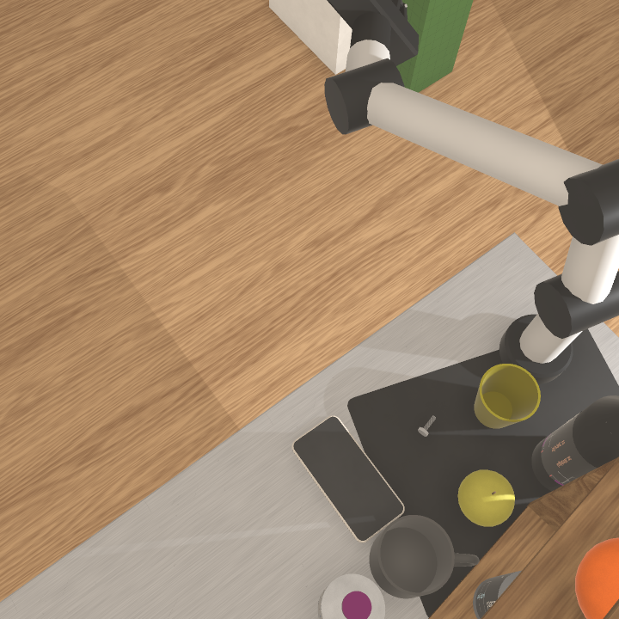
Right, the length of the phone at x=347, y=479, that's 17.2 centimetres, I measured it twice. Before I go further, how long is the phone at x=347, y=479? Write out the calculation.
True size = 17.2 cm (your figure)
Answer: 17.2 cm
